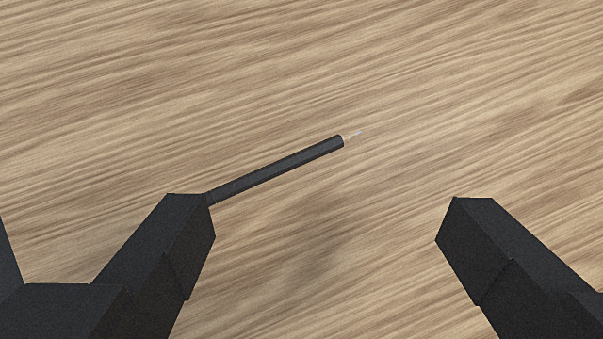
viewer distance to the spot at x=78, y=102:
14.1 centimeters
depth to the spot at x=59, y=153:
13.9 centimeters
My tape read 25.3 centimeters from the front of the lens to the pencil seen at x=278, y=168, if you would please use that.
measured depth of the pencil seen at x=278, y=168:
25.3 centimeters
